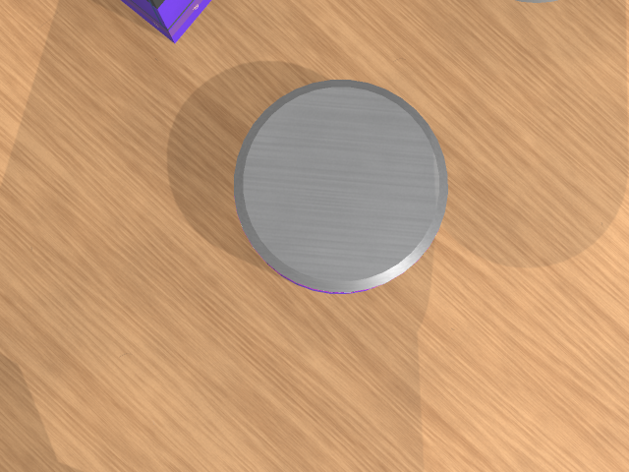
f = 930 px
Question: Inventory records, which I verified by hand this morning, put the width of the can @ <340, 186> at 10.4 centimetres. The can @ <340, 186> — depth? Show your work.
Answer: Physical size = 10.4 cm, as given
Opposite edges: (234, 186), (447, 186)
Size in the image = 447 - 234 = 213 px
Depth = focal length * physical size / size in the image = 930 * 10.4 / 213 = 45.4 cm
